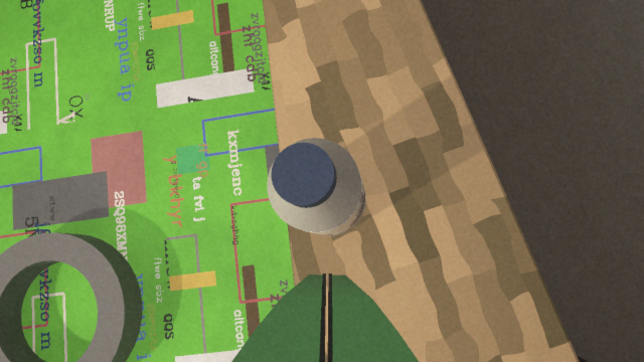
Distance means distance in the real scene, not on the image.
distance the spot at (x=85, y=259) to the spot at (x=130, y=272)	31 mm
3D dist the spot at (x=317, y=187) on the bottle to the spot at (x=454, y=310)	153 mm
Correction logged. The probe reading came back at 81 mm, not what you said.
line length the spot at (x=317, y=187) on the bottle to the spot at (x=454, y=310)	81 mm
